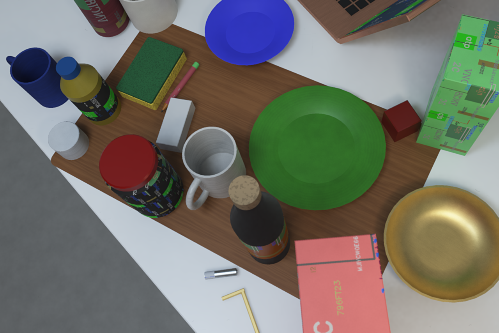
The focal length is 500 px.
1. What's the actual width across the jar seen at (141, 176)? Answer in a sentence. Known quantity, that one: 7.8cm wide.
The answer is 7.8cm.
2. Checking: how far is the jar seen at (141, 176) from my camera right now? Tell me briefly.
63cm.
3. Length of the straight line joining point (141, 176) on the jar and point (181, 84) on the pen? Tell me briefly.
Straight line: 24.2cm.
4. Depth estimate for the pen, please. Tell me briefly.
82cm.
